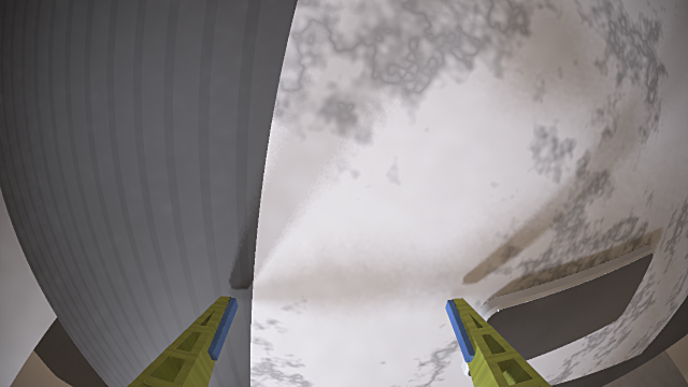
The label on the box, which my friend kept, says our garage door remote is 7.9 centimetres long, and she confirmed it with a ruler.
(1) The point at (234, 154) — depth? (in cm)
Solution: ~8.7 centimetres
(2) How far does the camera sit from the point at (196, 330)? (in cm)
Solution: ~8.7 centimetres
